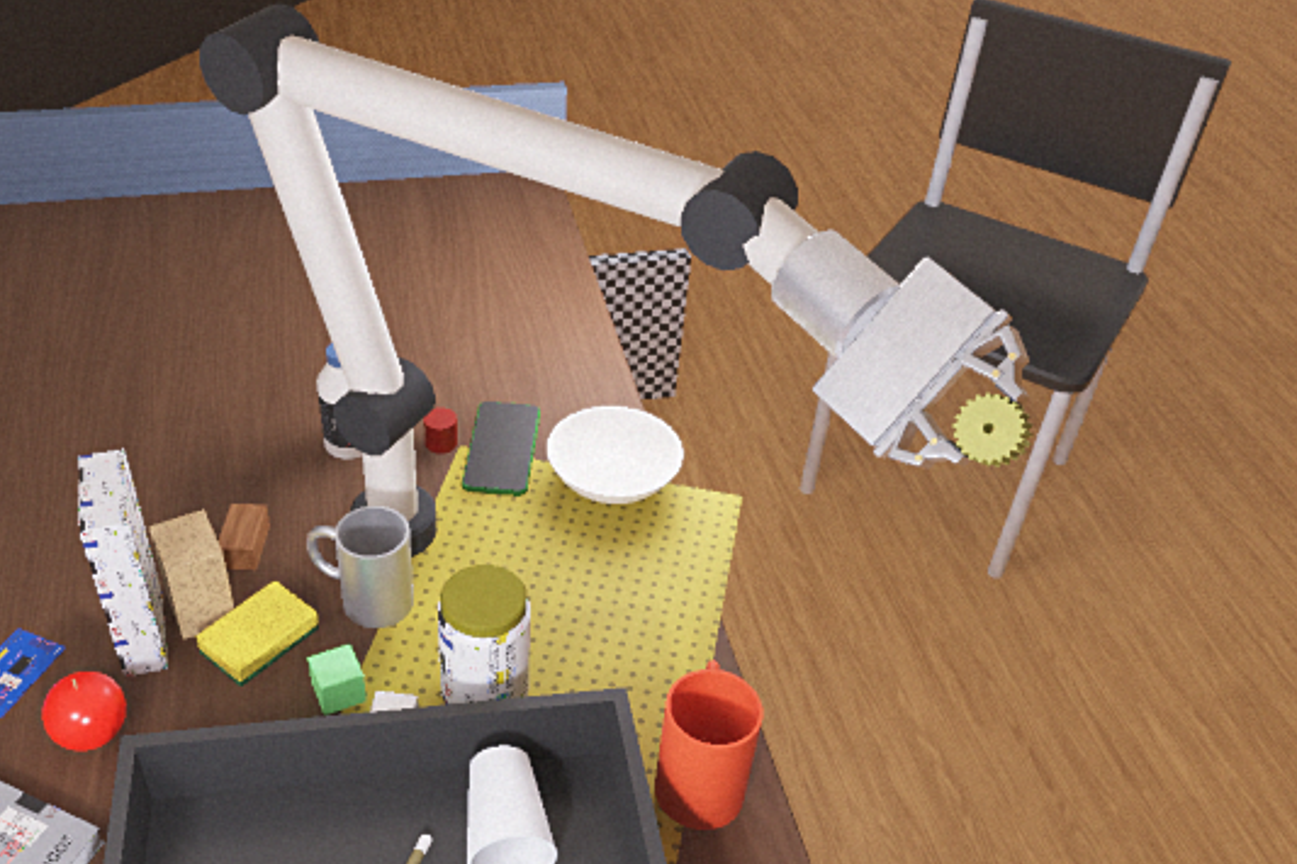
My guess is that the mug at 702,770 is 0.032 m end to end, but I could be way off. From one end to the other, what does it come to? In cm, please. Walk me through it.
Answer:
Distance from the camera ≈ 100.6 cm
Edge pixels: (691, 825), (721, 672)
Size in the image = √((721 − 691)² + (825 − 672)²) = 156 px
Focal length ≈ 1260 px
True size = distance from the camera × size in the image / focal length = 100.6 × 156 / 1260 = 12.5 cm
